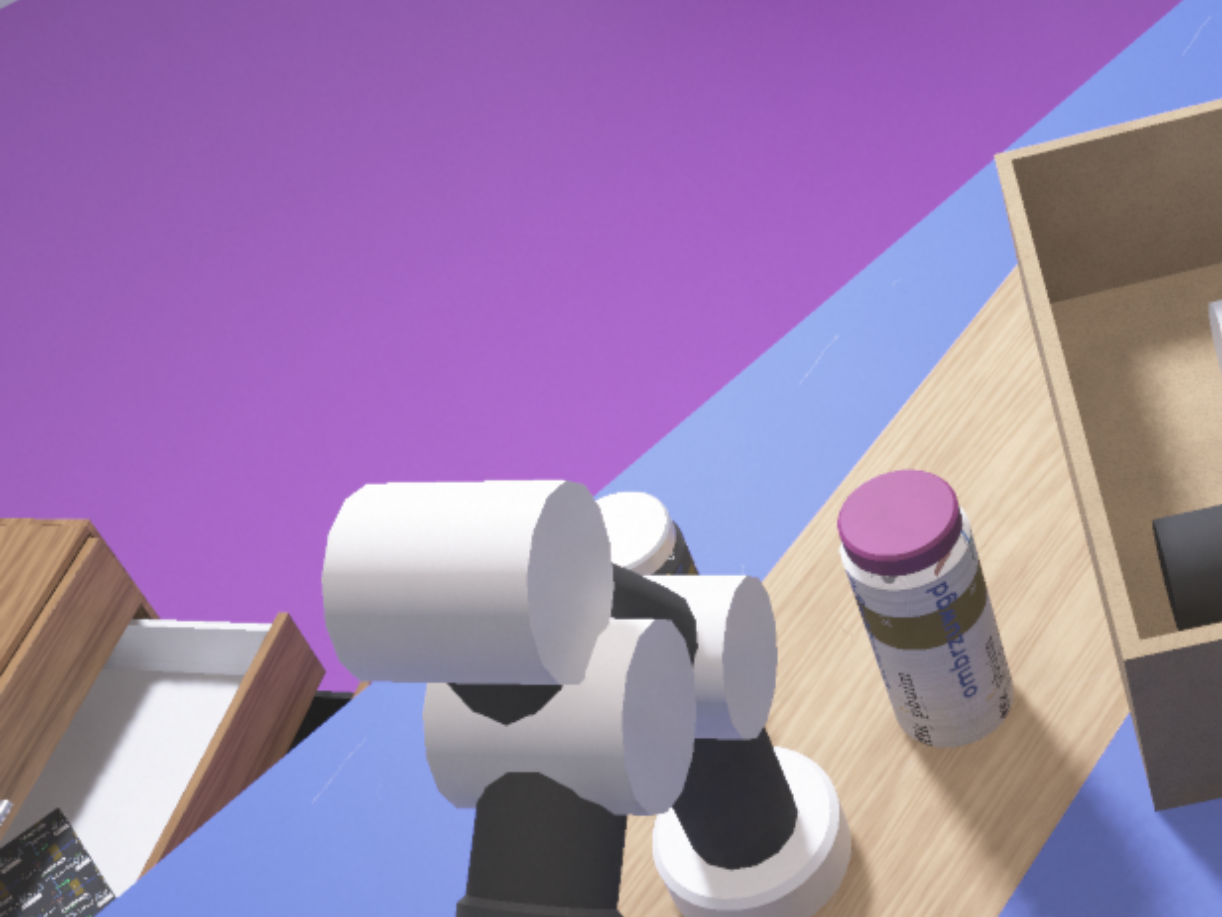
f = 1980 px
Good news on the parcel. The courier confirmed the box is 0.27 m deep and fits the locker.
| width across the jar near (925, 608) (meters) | 0.06 |
